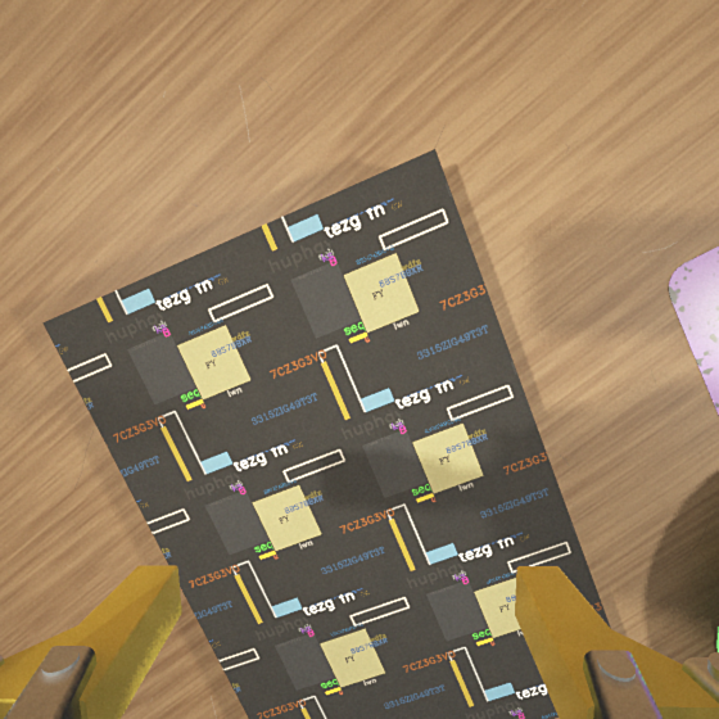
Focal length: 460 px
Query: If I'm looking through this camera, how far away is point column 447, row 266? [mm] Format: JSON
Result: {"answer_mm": 166}
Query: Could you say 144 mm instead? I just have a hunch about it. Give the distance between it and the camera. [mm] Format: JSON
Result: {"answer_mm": 166}
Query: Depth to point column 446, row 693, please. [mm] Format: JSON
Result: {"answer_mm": 196}
